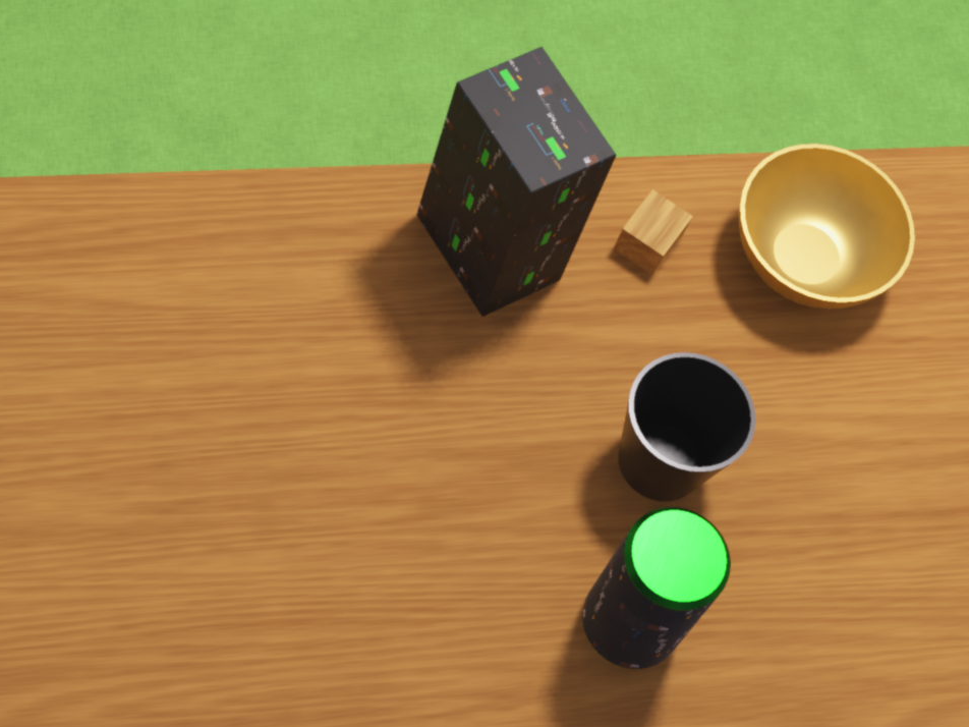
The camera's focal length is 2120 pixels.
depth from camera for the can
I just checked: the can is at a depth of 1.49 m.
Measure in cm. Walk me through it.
Depth = 149.0 cm, as given
Answer: 149.0 cm
